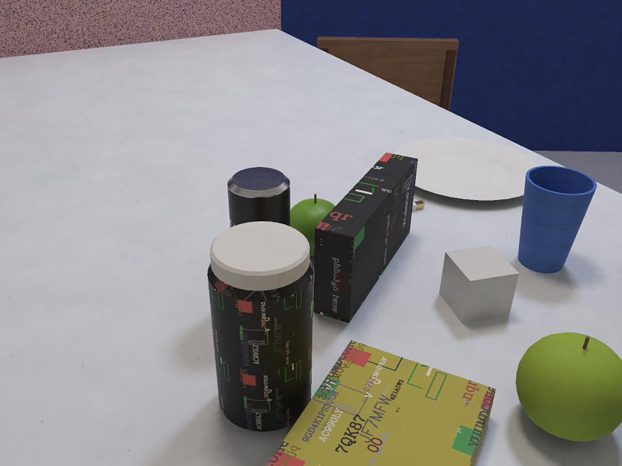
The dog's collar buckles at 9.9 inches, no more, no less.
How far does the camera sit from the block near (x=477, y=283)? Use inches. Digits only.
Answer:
21.2
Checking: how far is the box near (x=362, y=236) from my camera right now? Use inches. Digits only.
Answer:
20.9
